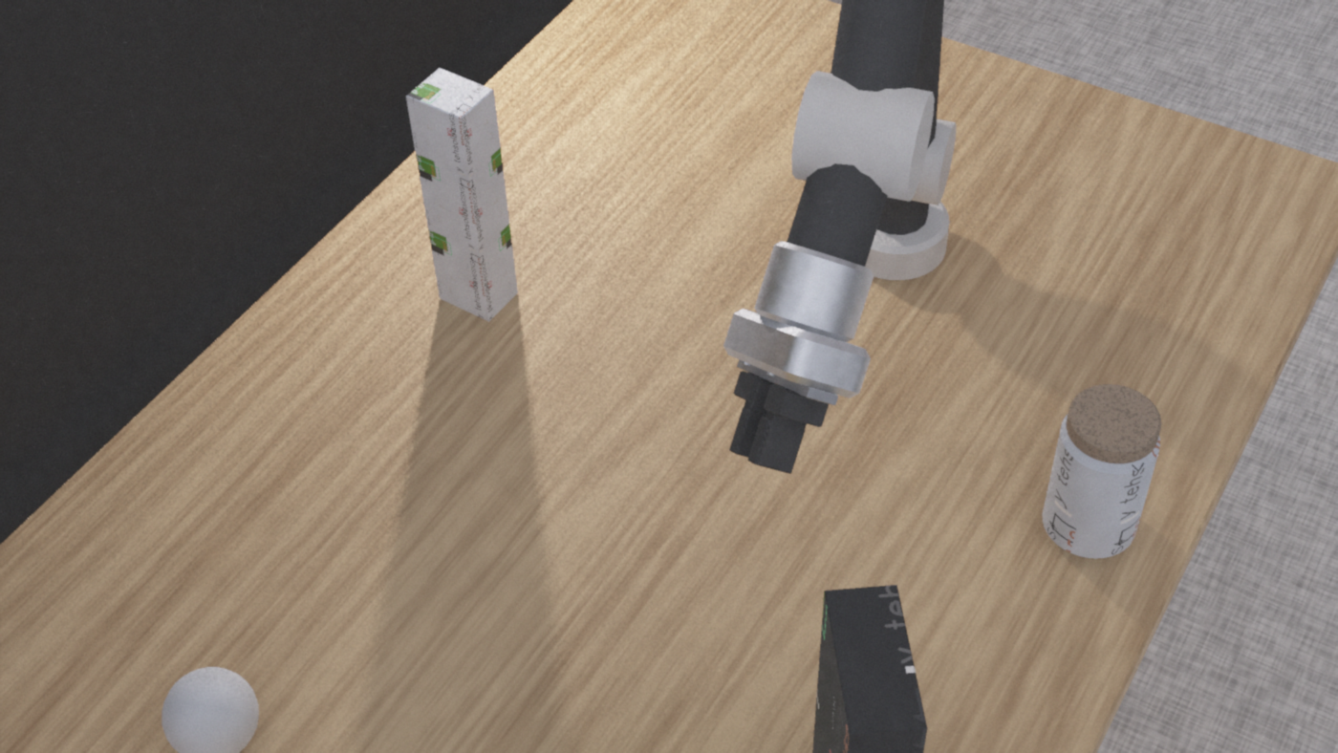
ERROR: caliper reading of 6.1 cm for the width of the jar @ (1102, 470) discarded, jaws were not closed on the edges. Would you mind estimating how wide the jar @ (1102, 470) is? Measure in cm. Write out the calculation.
Distance ≈ 110.7 cm
Endpoints: (1054, 461), (1150, 481)
Apparent size = √((1150 - 1054)² + (481 - 461)²) = 98 px
Focal length ≈ 1760 px
Actual size = distance · apparent size / focal length = 110.7 · 98 / 1760 = 6.2 cm
